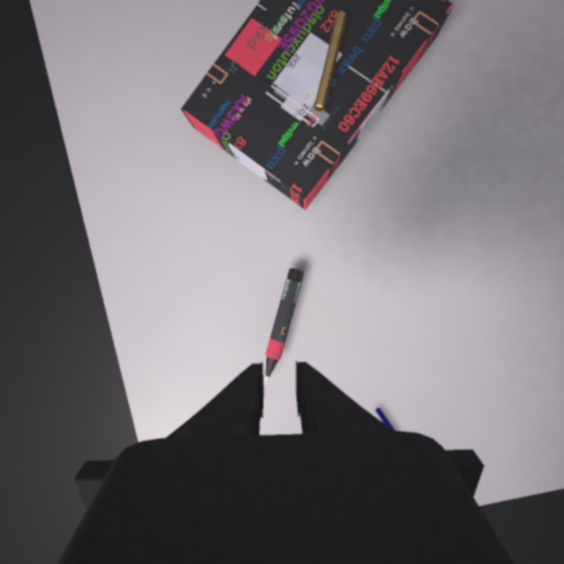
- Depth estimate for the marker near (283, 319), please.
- 23.8cm
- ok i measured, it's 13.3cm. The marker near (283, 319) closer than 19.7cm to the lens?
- yes
